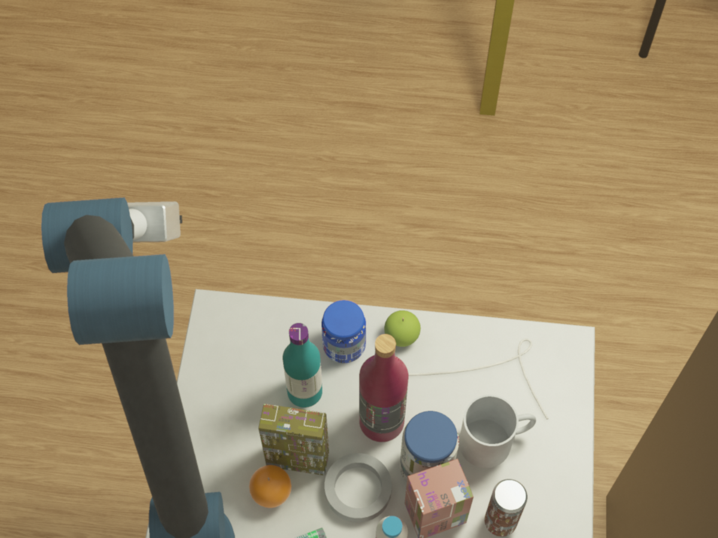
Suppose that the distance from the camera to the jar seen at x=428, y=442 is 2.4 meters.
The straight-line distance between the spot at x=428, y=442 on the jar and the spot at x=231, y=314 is 0.64 meters.
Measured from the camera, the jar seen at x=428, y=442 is 2.4 meters away.
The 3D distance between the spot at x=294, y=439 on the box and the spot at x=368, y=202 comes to 2.11 meters.
